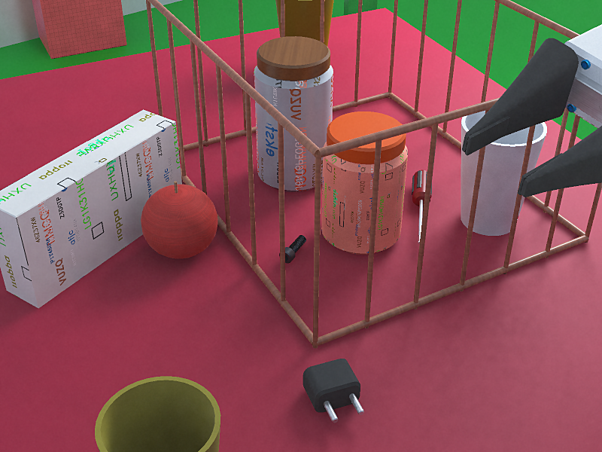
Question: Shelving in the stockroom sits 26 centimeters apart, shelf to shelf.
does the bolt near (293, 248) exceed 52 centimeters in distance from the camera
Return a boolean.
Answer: true

